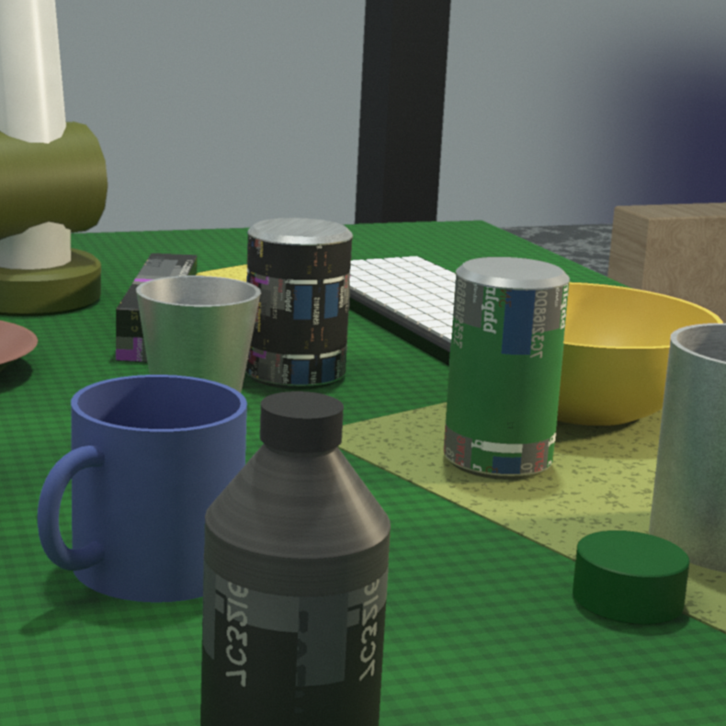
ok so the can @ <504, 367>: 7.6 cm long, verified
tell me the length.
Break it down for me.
Real span ≈ 7.6 cm, as given
No estimate is needed, so the answer is 7.6 cm.
